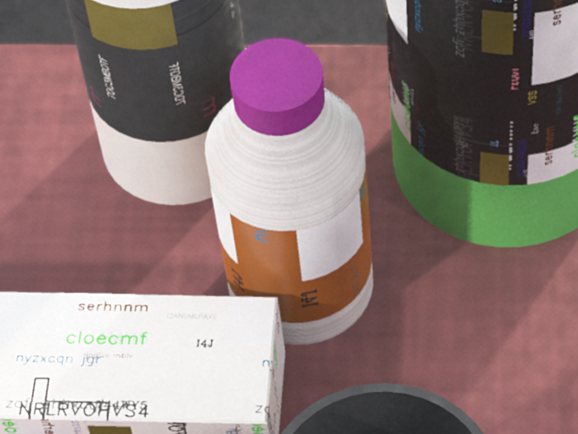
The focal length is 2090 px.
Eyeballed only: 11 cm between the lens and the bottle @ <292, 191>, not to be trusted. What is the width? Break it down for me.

Depth: about 70.7 cm
Endpoints: (214, 203), (366, 179)
Span in pixels = sqrt((366 - 214)^2 + (203 - 179)^2) = 154 px
Actual span = depth * span in pixels / focal length = 70.7 * 154 / 2090 = 5.2 cm
